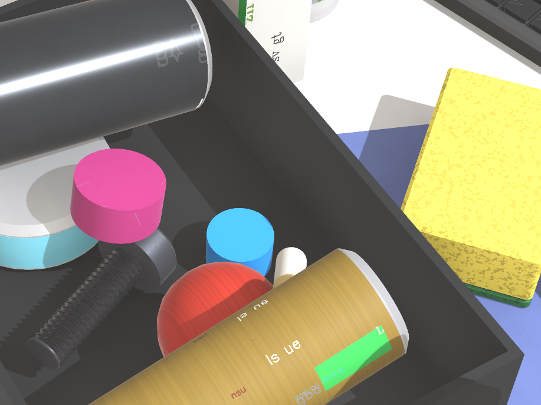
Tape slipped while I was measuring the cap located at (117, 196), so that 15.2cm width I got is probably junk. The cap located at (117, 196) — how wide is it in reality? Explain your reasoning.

Depth ≈ 71.7 cm
Endpoints: (72, 189), (162, 202)
Size in pixels = √((162 − 72)² + (202 − 189)²) = 91 px
Focal length ≈ 1520 px
Physical size = depth × size in pixels / focal length = 71.7 × 91 / 1520 = 4.3 cm
